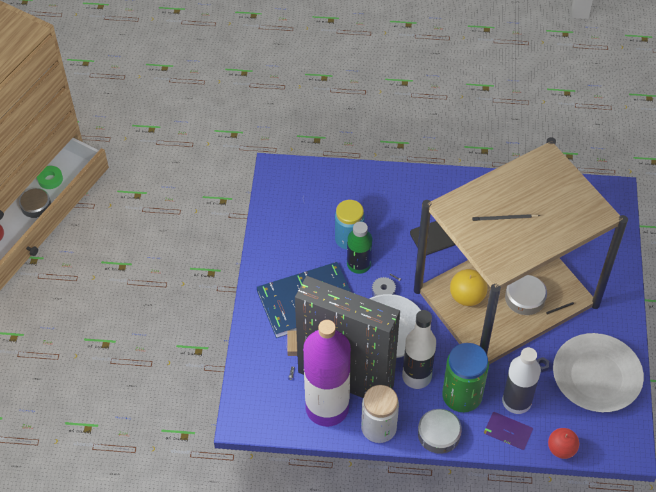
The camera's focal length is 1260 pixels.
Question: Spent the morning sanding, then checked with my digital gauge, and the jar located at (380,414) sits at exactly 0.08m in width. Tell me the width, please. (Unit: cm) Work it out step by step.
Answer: Physical size ≈ 8.0 cm (as stated)
No estimate is needed, so the answer is 8.0 cm.
